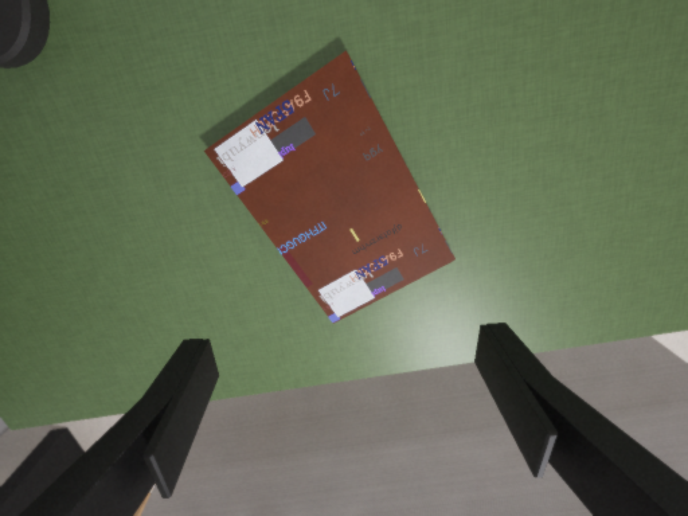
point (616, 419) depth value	61.2 centimetres
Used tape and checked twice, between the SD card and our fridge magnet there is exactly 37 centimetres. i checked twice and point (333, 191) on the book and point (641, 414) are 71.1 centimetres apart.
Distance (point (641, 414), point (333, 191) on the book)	71.1 centimetres
